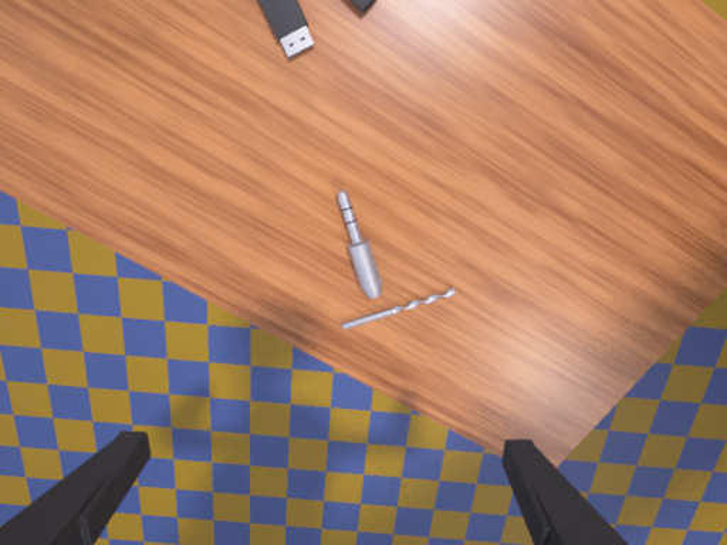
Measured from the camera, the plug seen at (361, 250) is 24.2 centimeters away.
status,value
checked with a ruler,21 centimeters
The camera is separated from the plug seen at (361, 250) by 21 centimeters.
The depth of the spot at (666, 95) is 19.6 centimeters.
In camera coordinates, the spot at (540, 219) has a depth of 21.5 centimeters.
